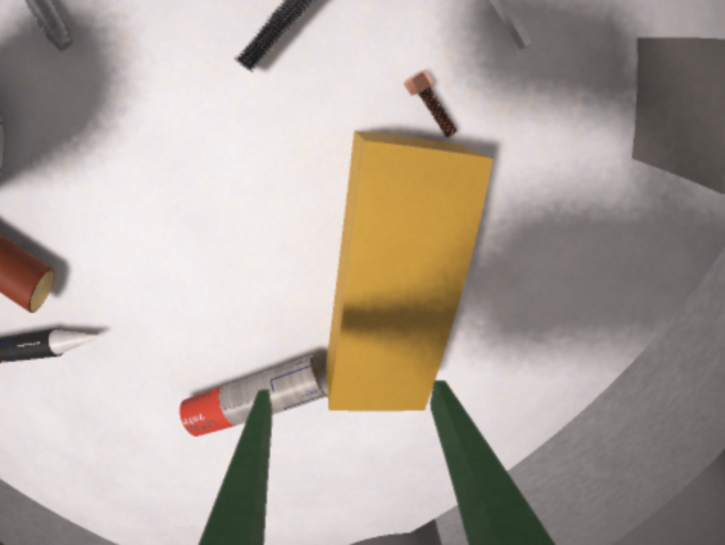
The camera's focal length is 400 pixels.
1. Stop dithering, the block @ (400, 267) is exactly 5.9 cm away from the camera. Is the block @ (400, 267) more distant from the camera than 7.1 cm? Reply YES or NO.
NO.
